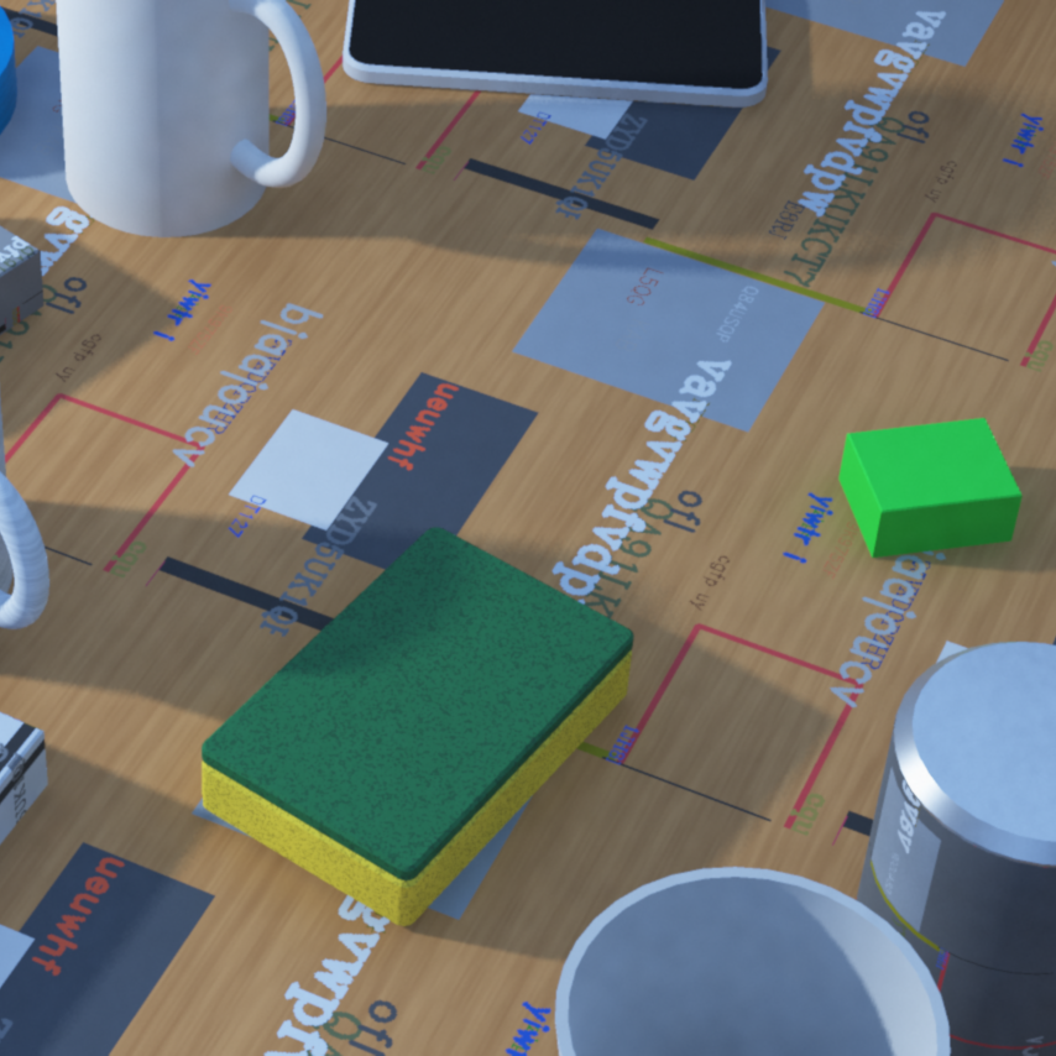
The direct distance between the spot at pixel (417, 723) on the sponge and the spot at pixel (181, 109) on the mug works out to 258 mm.
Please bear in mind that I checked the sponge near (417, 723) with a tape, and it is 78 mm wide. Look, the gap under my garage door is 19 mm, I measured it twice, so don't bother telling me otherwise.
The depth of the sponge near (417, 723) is 884 mm.
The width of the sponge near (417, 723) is 78 mm.
